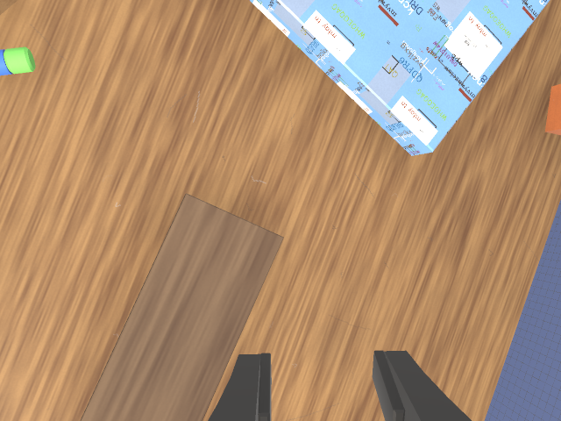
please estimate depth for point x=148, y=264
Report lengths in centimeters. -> It's 20.4 cm away.
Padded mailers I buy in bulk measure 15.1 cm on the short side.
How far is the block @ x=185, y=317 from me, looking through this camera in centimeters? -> It's about 16.8 cm away.
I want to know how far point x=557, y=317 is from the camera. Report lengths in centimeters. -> Roughly 47.6 cm from the viewpoint.
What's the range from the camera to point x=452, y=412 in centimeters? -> The camera is 8.2 cm from point x=452, y=412.
